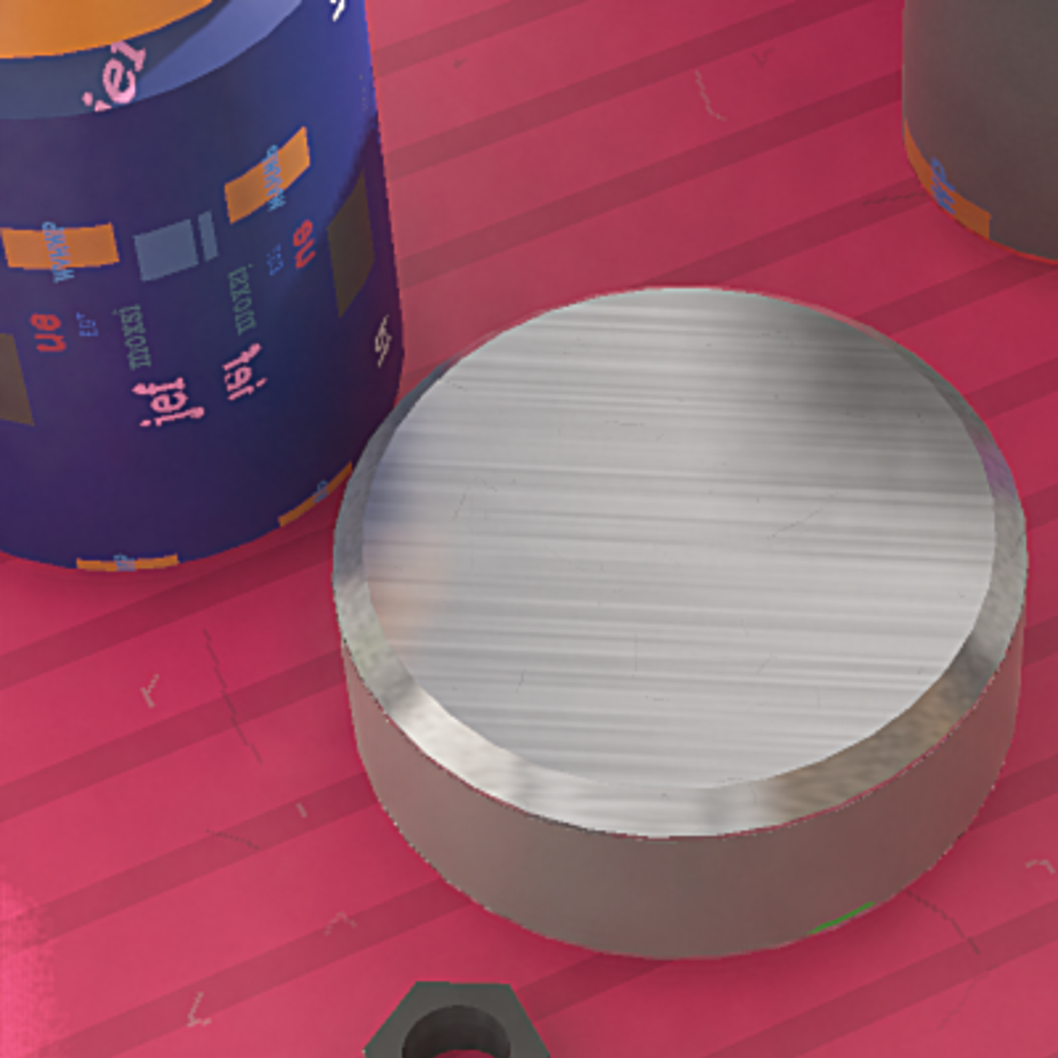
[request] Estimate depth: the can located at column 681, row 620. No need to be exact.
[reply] approximately 51 centimeters
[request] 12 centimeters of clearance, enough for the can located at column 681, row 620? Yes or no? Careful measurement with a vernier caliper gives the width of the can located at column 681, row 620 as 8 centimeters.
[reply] yes
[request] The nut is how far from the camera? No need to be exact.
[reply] approximately 50 centimeters
